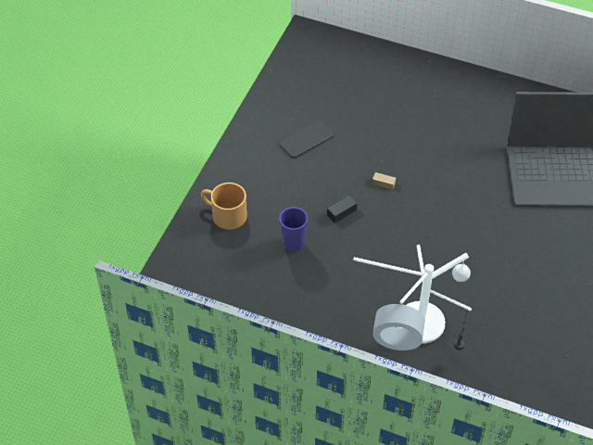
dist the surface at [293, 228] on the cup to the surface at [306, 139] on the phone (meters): 0.39
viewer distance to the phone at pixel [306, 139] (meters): 3.17
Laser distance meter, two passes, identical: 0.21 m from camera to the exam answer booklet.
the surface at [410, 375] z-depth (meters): 2.47
